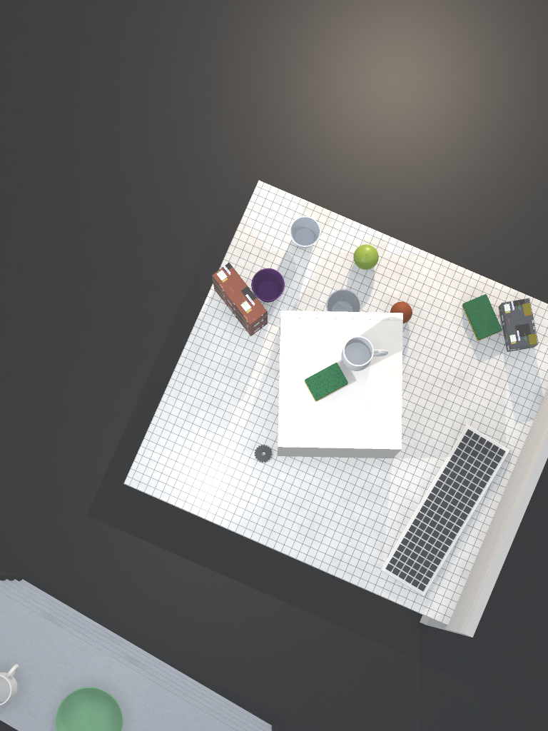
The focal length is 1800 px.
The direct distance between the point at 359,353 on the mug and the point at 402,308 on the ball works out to 0.3 m.
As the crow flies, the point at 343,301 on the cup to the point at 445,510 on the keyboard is 0.6 m.
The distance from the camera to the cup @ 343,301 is 4.6 m.
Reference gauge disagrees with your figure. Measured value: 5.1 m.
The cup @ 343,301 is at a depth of 5.1 m.
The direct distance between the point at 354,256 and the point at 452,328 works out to 0.3 m.
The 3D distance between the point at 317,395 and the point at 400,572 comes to 0.6 m.
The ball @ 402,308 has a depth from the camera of 5 m.
